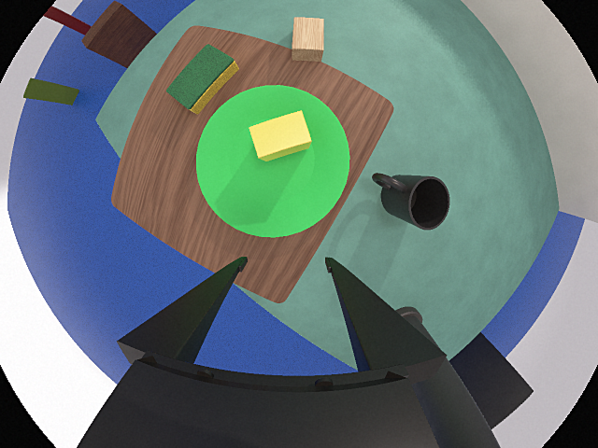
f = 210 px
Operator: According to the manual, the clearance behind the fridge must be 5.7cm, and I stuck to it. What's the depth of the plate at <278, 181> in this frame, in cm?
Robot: 28.2cm
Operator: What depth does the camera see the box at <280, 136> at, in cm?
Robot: 20.8cm
